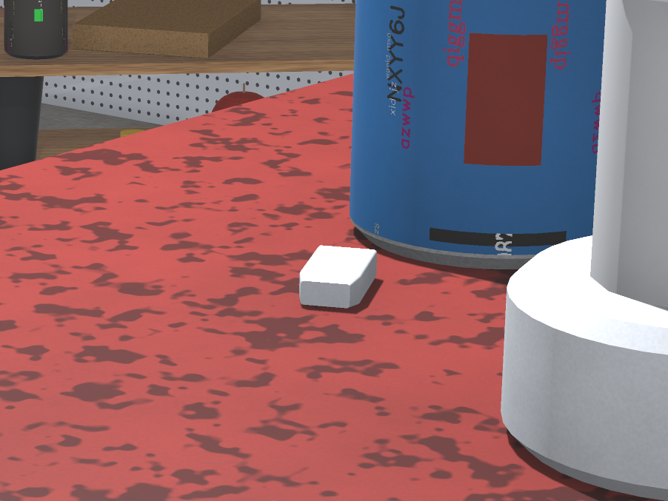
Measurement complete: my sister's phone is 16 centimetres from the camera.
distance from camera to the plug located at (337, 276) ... 60 centimetres
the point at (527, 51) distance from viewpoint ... 62 centimetres
